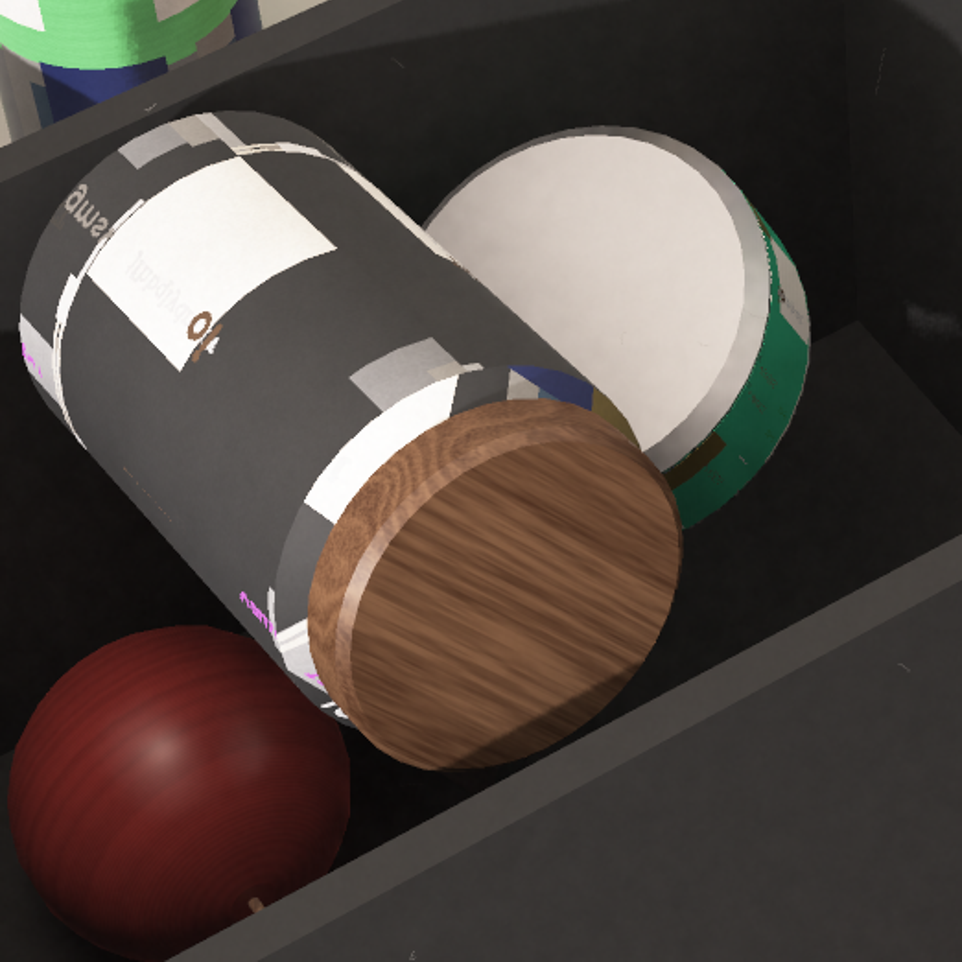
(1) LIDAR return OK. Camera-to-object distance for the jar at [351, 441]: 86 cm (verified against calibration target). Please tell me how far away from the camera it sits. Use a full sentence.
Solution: Relative to the camera, the jar at [351, 441] sits at a depth of 86 cm.
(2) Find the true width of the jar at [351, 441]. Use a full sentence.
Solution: Edge to edge, the jar at [351, 441] spans 8.6 cm.
